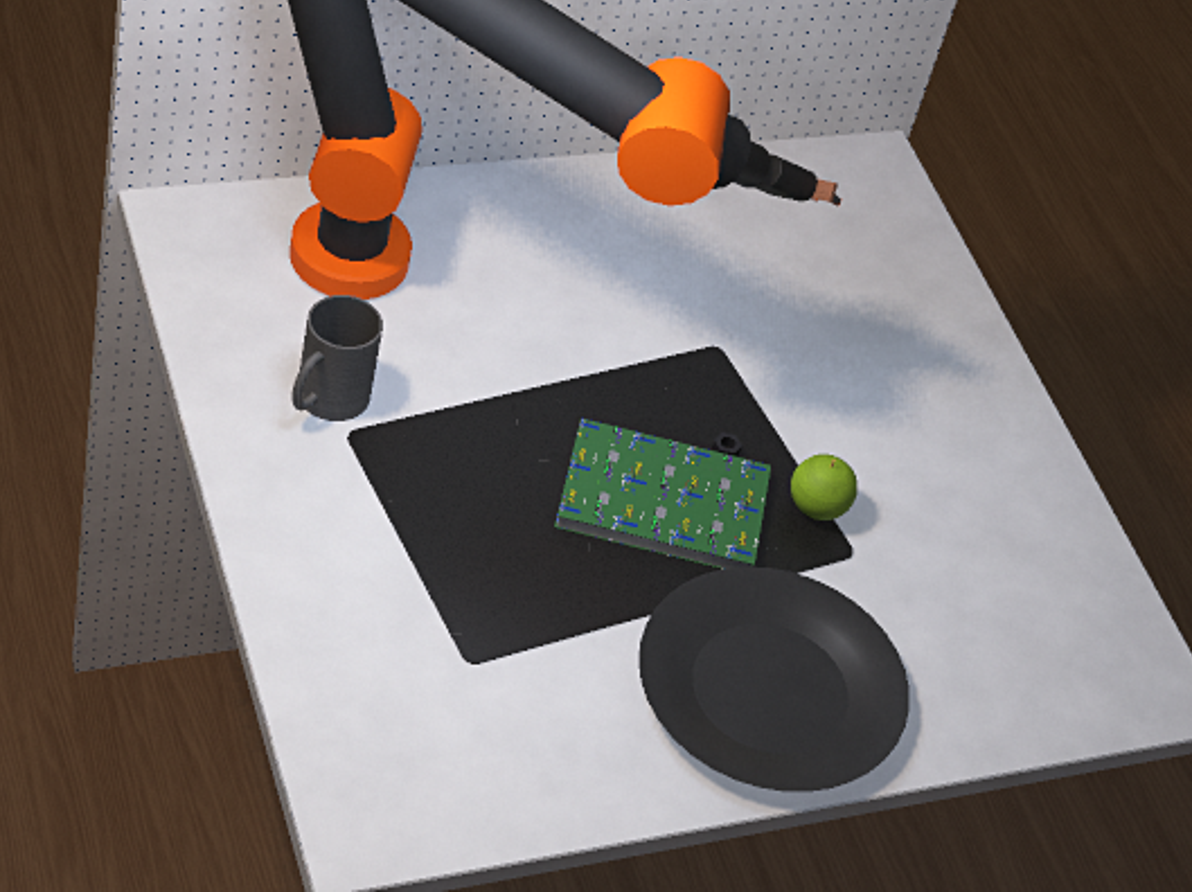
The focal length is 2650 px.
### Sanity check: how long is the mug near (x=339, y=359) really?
approx. 0.4 ft

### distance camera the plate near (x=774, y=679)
approx. 8.5 ft

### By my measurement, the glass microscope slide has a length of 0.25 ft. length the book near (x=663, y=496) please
approx. 0.7 ft

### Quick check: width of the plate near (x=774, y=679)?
approx. 0.9 ft

